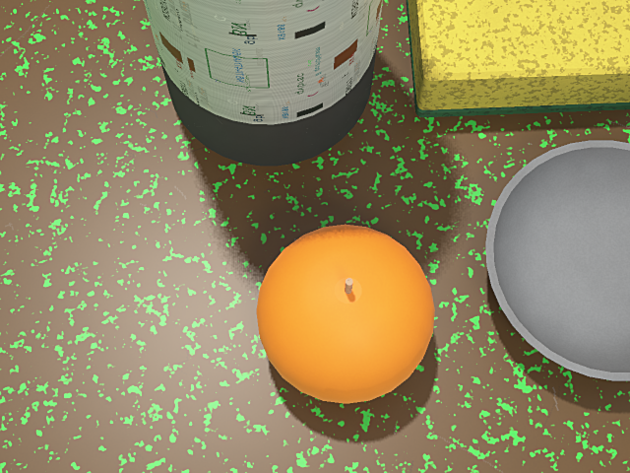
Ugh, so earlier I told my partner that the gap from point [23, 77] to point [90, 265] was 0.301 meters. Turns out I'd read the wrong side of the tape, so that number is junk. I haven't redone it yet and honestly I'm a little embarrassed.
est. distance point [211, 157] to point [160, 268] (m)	0.052
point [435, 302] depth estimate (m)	0.413
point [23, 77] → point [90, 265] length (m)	0.091
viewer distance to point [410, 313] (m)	0.357
